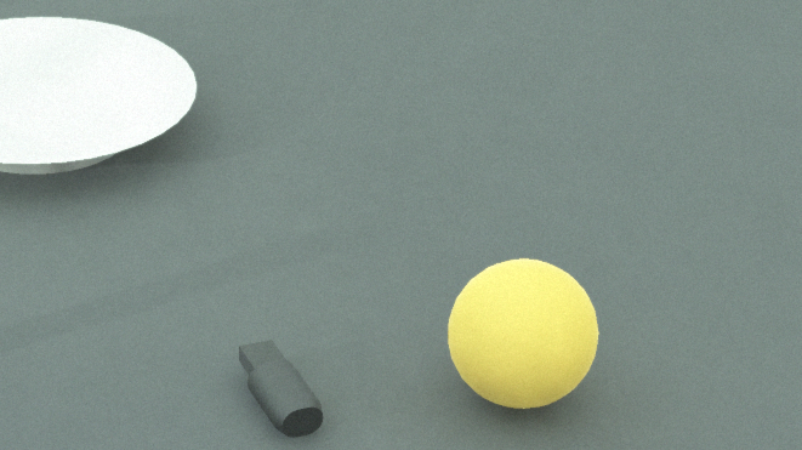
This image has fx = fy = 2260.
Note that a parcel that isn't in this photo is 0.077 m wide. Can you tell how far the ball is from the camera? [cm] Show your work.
Actual size ≈ 5.3 cm
Endpoints: (448, 334), (597, 334)
Apparent size = 597 - 448 = 149 px
Depth = focal length * actual size / apparent size = 2260 * 5.3 / 149 = 80.4 cm
